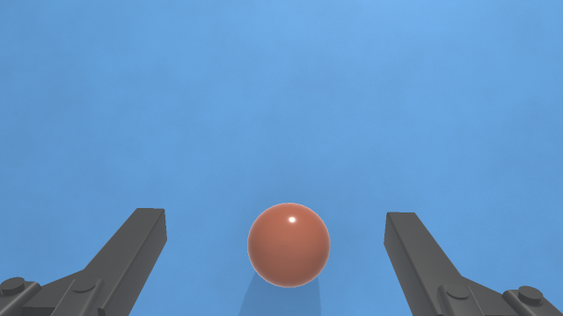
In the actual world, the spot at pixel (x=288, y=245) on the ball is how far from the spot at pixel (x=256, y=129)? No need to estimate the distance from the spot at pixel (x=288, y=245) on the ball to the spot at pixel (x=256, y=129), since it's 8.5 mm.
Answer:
Roughly 8.5 cm. The 8.5 mm figure must have the wrong number or unit.
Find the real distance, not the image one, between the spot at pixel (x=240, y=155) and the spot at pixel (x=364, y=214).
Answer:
Roughly 8 cm.
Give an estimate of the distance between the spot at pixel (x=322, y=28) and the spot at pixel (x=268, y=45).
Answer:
Approximately 3.5 cm.
